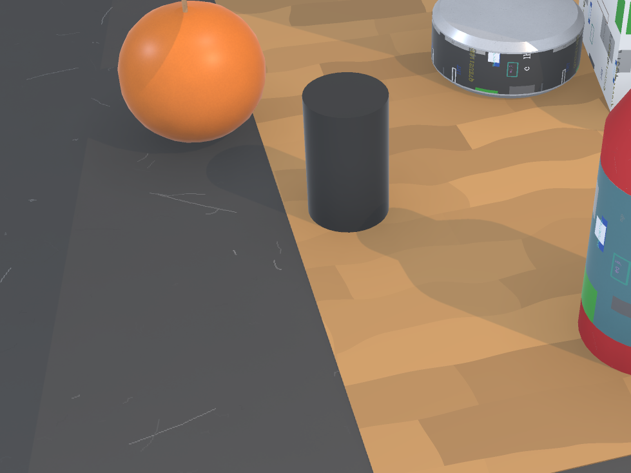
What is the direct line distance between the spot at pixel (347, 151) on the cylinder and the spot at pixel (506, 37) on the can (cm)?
14.7

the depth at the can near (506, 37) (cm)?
60

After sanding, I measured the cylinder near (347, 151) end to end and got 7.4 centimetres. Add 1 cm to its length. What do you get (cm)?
8.4

